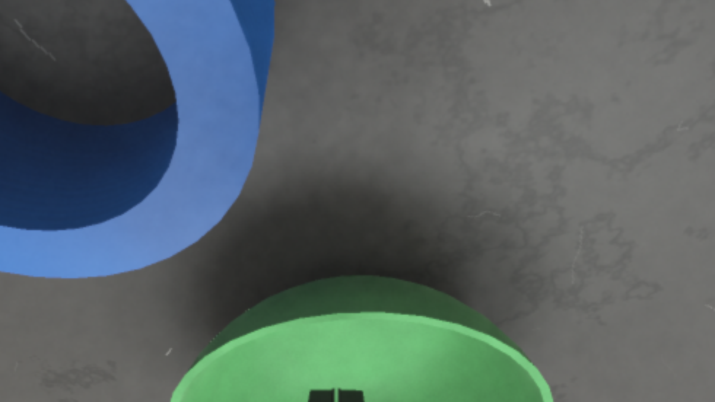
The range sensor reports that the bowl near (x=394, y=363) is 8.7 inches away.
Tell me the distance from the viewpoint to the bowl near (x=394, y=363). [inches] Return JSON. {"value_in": 8.7}
